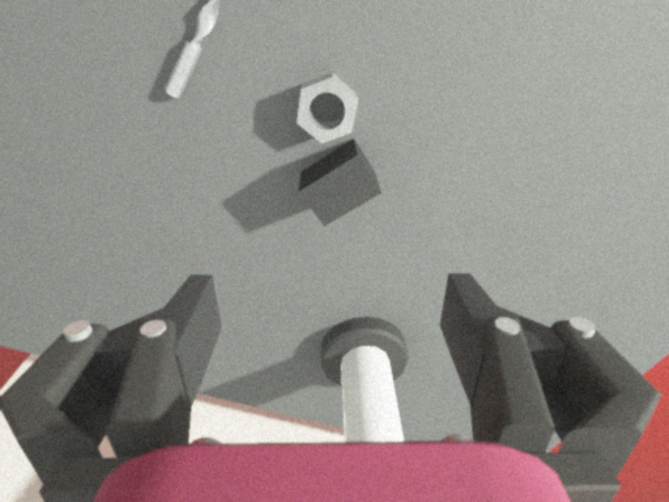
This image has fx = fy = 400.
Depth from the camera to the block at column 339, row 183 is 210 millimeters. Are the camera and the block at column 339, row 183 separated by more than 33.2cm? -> nope
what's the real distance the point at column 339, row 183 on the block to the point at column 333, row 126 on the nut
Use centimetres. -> 3.1
